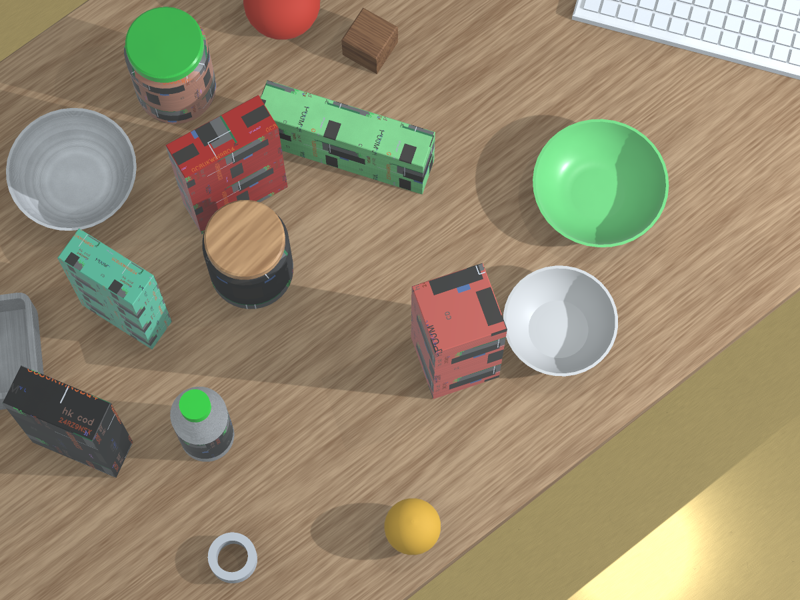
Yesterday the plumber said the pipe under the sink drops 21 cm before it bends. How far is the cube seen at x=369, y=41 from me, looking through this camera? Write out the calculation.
Physical span ≈ 5.1 cm
Edges: (349, 29), (390, 52)
Span in the image = √((390 − 349)² + (52 − 29)²) = 47 px
Focal length ≈ 2110 px
Depth = focal length × physical span ÷ span in the image = 2110 × 5.1 ÷ 47 = 229.0 cm
